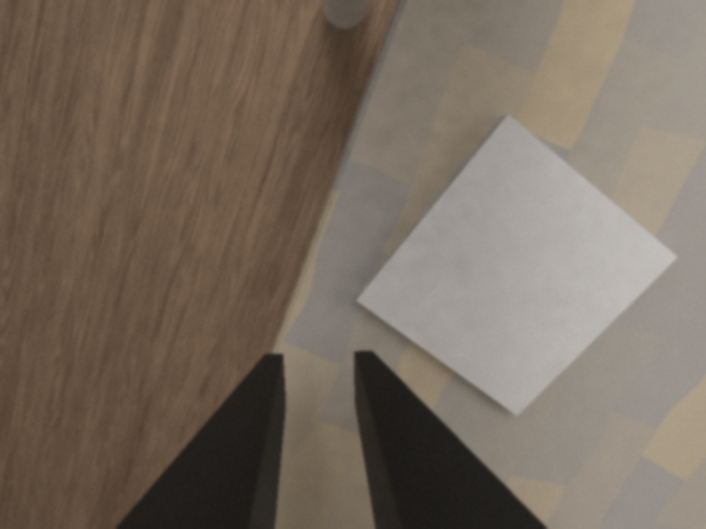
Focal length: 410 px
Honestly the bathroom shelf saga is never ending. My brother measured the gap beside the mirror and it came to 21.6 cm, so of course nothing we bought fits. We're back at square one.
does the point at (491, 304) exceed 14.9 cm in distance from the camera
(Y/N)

Y

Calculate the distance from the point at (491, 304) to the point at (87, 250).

Straight line: 101.1 cm.

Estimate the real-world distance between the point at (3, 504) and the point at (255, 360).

I get 87.8 cm.

